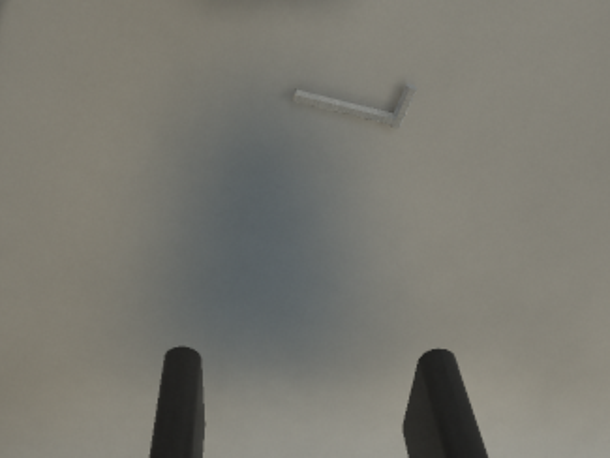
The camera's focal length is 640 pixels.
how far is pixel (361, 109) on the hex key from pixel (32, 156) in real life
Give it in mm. About 110mm
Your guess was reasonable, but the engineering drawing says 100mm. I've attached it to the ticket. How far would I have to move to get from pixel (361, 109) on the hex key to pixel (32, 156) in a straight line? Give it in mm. 100mm
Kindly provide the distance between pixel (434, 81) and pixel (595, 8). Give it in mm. About 44mm
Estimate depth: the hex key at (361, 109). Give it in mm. About 187mm
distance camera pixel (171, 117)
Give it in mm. About 187mm
